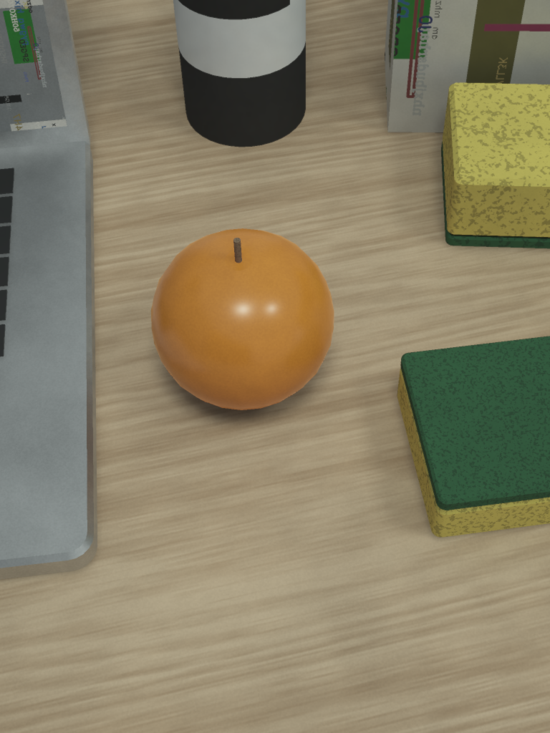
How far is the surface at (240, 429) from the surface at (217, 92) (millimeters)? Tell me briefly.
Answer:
Just about 171 mm.
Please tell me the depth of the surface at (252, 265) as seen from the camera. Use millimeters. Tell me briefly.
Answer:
Roughly 371 mm from the viewpoint.
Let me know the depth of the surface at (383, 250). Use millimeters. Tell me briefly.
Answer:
Somewhere near 462 mm.
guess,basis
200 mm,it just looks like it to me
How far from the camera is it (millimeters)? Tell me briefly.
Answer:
462 mm, roughly.
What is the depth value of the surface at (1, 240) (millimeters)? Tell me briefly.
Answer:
Estimated at 454 mm.
